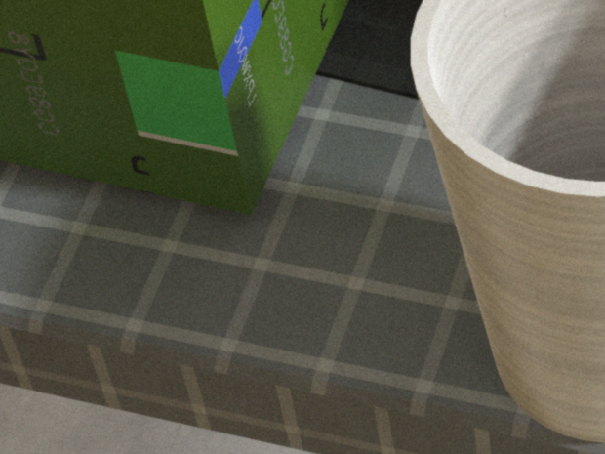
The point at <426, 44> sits 0.367 meters from the camera.
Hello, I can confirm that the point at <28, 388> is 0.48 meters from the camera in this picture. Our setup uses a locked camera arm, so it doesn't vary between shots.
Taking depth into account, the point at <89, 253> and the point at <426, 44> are 0.124 meters apart.
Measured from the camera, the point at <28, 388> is 0.48 meters away.
